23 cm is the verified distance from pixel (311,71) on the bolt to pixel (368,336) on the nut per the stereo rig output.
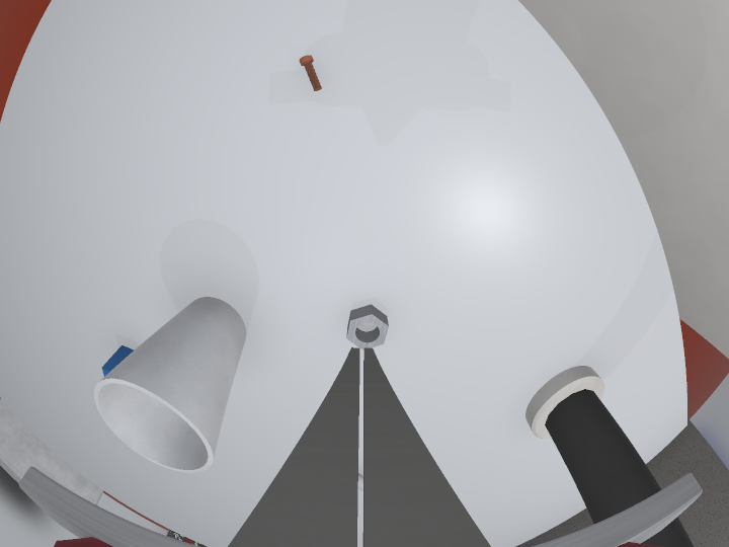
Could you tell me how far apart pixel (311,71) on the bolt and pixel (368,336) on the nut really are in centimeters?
23 cm
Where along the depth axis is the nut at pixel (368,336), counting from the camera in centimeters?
28.6 cm
